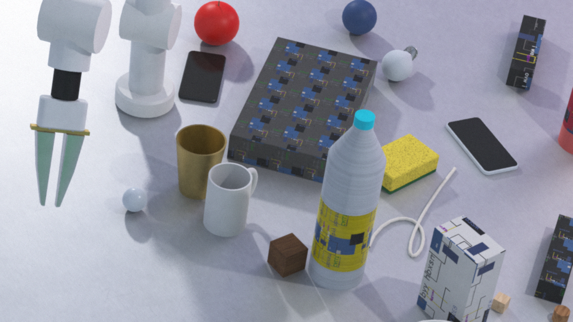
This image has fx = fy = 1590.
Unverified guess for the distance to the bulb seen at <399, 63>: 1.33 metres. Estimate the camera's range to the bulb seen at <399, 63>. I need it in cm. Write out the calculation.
Real size: about 5.7 cm
Endpoints: (381, 69), (411, 61)
Size in the image = sqrt((411 - 381)^2 + (69 - 61)^2) = 31 px
Distance from the camera = focal length * real size / size in the image = 1590 * 5.7 / 31 = 292.4 cm
